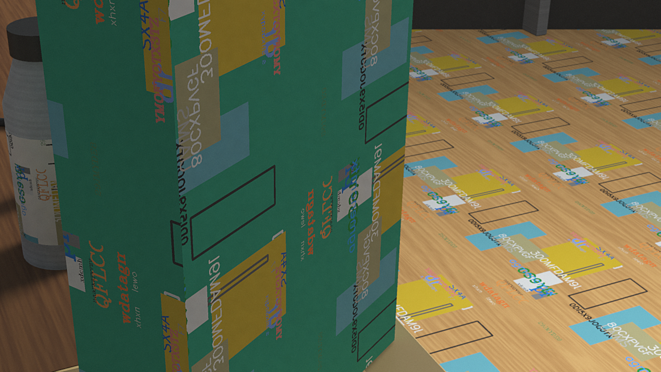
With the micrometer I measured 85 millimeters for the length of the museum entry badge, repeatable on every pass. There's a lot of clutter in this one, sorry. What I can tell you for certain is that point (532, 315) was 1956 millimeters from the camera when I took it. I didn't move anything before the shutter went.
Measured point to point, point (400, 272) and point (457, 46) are 1390 millimeters apart.
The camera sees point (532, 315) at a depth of 1956 millimeters.
